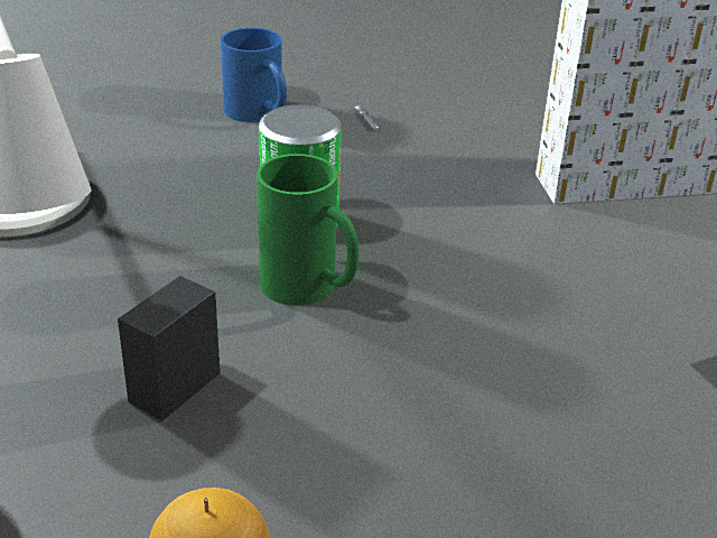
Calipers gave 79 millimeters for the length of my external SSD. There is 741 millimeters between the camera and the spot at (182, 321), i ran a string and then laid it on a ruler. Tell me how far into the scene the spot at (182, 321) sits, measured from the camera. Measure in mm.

741

